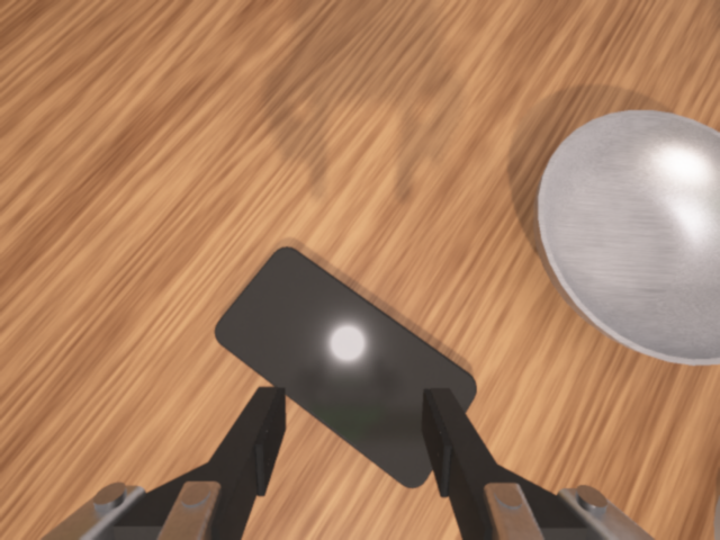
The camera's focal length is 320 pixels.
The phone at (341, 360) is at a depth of 18 centimetres.
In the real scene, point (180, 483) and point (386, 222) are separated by 18 centimetres, point to point.
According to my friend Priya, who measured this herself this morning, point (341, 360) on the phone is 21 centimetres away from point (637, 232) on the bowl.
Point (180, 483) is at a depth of 6 centimetres.
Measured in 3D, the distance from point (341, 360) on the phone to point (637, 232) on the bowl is 21 centimetres.
